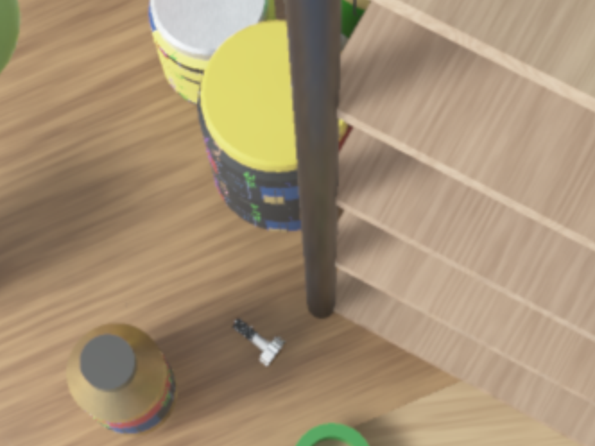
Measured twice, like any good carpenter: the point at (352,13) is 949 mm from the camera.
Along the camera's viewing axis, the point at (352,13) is 949 mm out.
